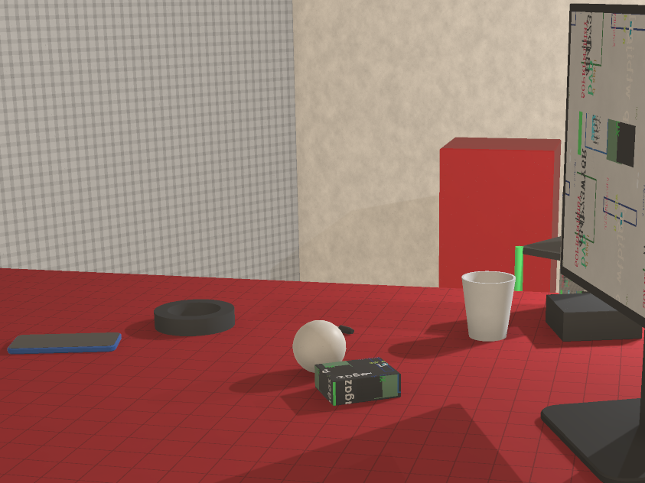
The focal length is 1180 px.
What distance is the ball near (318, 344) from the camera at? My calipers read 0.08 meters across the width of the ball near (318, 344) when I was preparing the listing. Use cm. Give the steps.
True size = 8.0 cm (from the question)
Edges: (293, 354), (342, 334)
Size in pixels = √((342 − 293)² + (354 − 334)²) = 53 px
Depth = focal length × true size ÷ size in pixels = 1180 × 8.0 ÷ 53 = 178.1 cm
